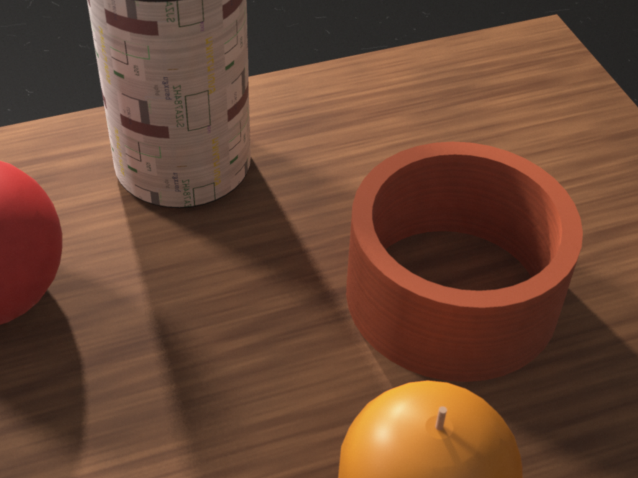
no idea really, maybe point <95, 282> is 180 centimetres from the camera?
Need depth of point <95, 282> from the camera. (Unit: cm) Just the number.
45
